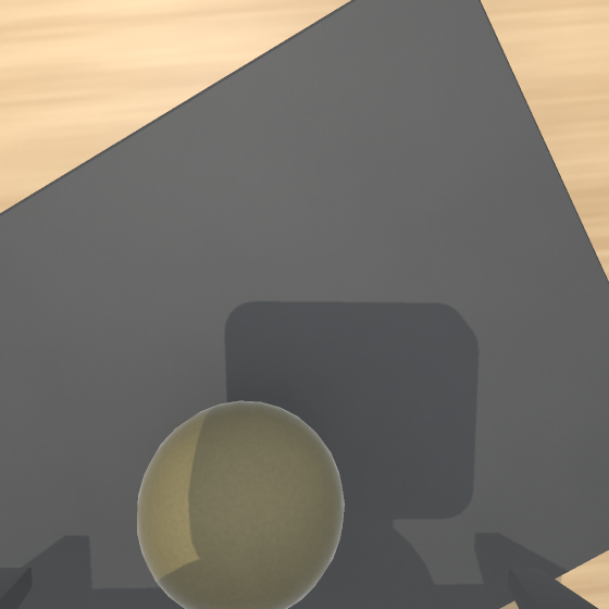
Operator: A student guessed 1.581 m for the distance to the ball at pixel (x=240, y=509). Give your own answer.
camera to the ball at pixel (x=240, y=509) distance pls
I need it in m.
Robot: 0.087 m.
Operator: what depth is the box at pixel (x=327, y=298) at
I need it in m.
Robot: 0.122 m.
